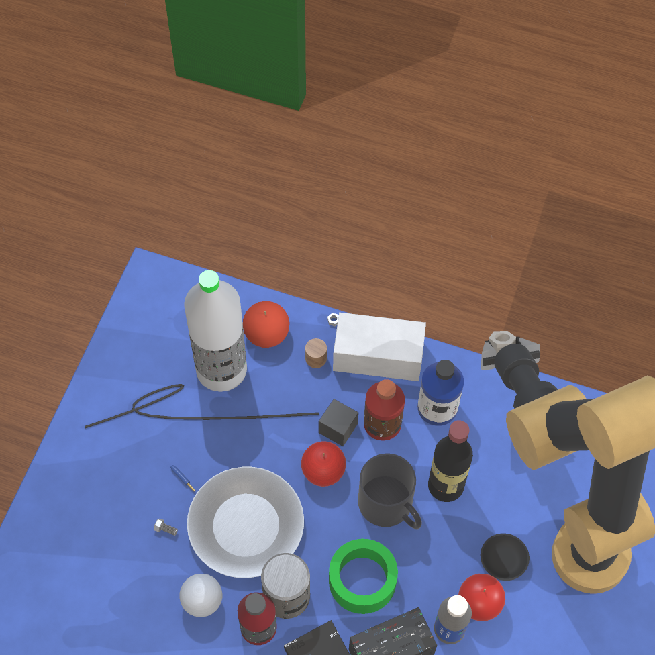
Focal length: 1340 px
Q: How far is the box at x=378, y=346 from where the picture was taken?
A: ~2.25 metres
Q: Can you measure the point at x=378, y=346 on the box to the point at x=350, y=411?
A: ~0.12 metres
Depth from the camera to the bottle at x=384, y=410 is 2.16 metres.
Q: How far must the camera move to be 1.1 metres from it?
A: 1.06 metres
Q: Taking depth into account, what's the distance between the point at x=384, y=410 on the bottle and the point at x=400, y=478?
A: ~0.12 metres
